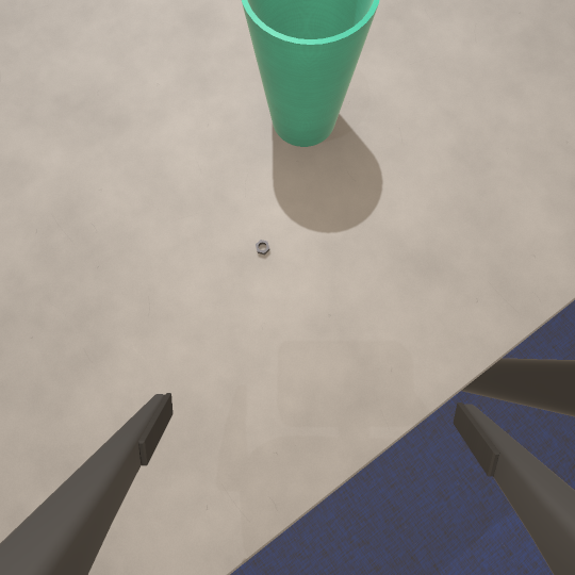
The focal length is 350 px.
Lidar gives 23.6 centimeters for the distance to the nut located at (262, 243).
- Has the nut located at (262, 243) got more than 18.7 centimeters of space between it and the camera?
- yes
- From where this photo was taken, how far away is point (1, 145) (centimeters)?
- 25.4 centimeters
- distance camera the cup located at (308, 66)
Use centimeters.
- 17 centimeters
